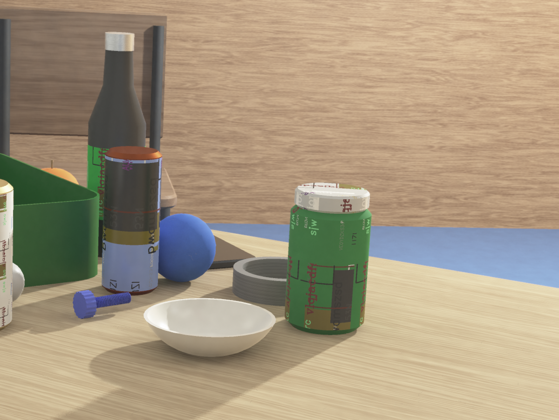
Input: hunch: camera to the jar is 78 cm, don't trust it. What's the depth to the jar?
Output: 104.3 cm
